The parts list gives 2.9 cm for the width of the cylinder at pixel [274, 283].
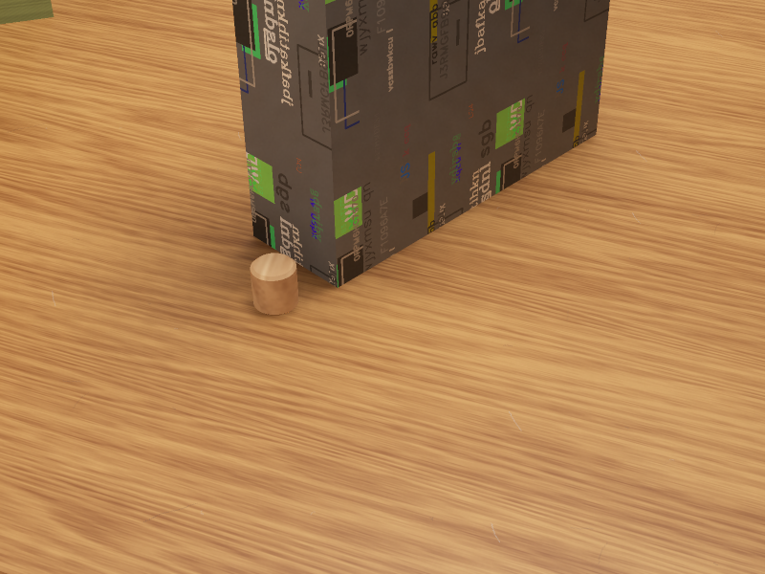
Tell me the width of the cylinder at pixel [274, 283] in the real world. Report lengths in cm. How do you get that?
Real span ≈ 2.9 cm (from the question)
There's nothing to calculate: the width is 2.9 cm.
